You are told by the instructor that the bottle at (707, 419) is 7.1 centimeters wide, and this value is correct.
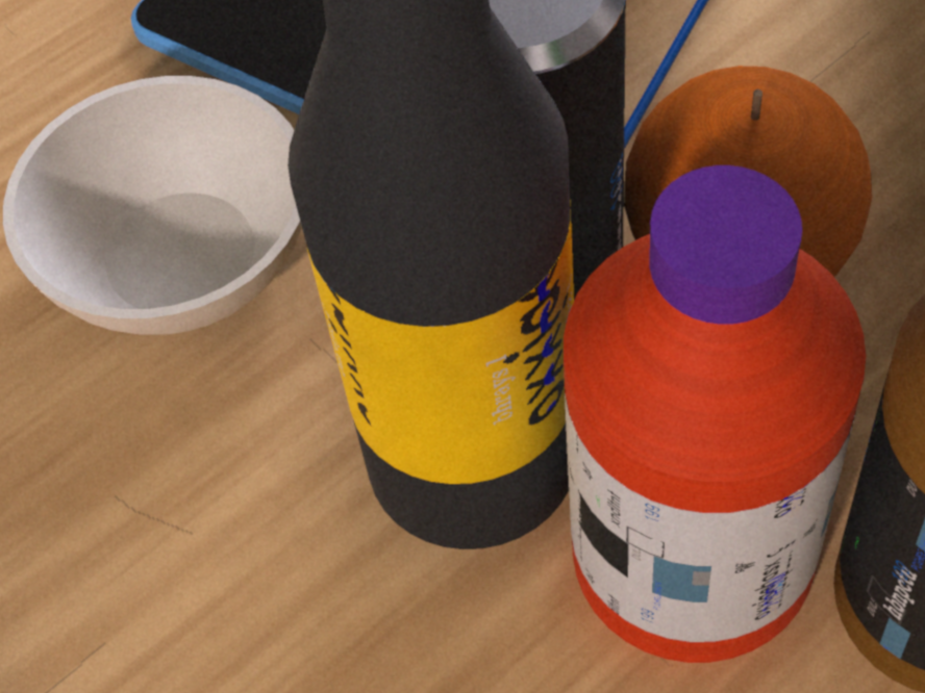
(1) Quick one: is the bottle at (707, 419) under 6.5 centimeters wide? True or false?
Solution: false
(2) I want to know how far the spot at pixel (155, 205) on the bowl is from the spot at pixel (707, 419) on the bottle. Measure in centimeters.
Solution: 27 centimeters
